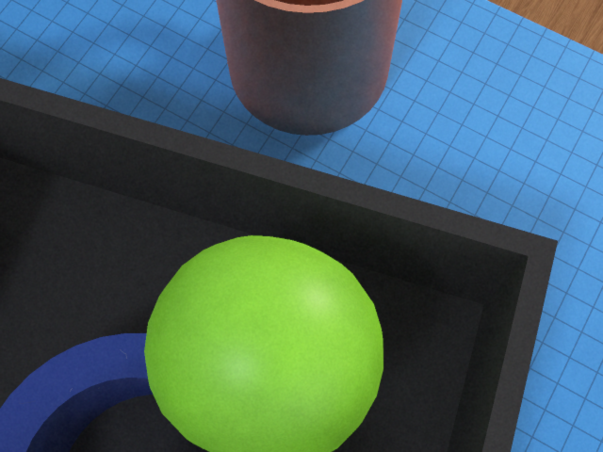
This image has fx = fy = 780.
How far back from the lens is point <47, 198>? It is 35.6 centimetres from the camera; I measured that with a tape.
35.6 centimetres from the camera.
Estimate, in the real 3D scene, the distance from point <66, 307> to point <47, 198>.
It comes to 5.3 centimetres.
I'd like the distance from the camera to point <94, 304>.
The camera is 33.9 centimetres from point <94, 304>.
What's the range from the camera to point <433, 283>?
33.3 centimetres from the camera.
